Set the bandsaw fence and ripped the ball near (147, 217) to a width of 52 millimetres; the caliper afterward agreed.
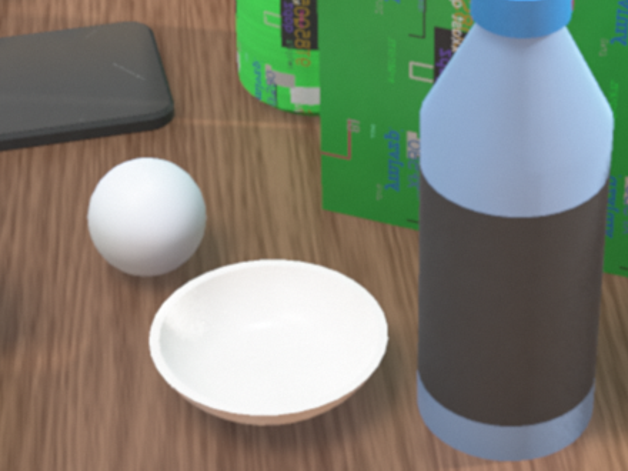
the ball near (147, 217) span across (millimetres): 52
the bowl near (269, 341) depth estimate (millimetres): 893
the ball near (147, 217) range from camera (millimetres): 908
